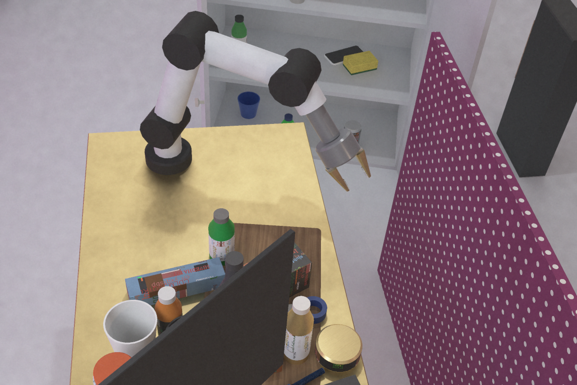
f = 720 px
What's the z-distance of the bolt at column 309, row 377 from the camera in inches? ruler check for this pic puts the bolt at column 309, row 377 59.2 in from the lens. 59.2 in from the camera.
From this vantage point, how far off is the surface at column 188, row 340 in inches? 39.1 in.
